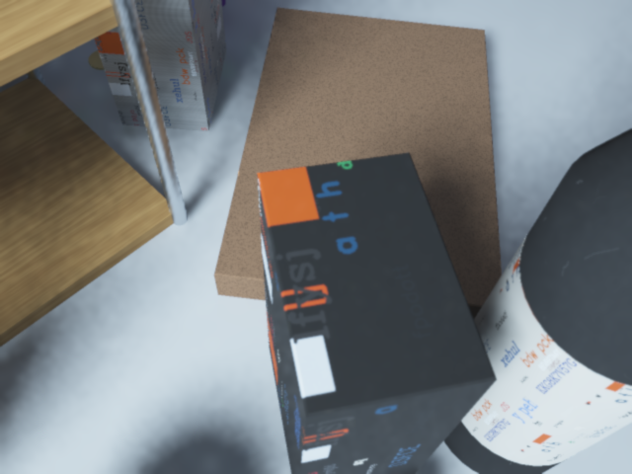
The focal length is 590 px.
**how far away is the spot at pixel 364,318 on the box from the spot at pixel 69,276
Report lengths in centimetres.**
24 cm

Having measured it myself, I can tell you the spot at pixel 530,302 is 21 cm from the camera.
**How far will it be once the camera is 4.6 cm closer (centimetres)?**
16.4 cm

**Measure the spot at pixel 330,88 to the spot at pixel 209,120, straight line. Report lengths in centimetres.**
9.6 cm

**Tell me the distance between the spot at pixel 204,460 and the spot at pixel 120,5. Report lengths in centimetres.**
23.6 cm

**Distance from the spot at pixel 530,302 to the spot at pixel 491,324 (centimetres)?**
4 cm

